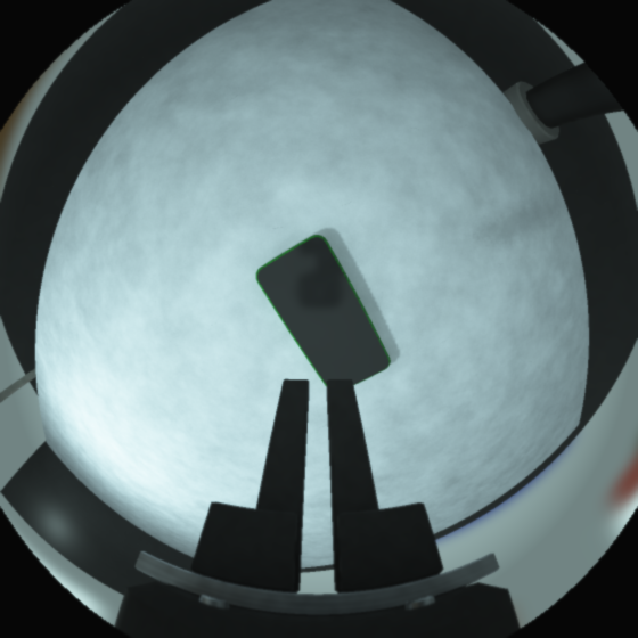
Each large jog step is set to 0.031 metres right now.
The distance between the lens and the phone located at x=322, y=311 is 0.195 metres.
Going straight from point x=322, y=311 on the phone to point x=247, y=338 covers 0.078 metres.
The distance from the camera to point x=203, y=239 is 0.183 metres.
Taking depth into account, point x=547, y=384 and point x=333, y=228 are 0.42 metres apart.
